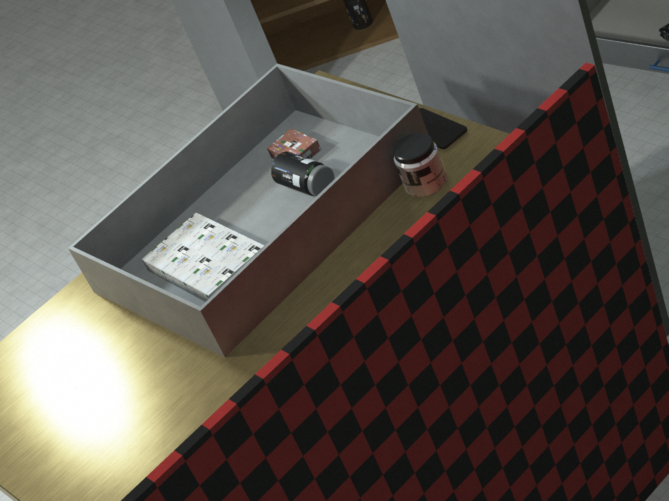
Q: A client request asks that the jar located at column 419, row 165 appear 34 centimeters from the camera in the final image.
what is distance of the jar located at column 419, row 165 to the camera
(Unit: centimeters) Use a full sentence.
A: Relative to the camera, the jar located at column 419, row 165 sits at a depth of 284 centimeters.
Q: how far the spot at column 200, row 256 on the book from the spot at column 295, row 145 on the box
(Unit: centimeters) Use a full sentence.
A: The direct distance between the spot at column 200, row 256 on the book and the spot at column 295, row 145 on the box works out to 34 centimeters.
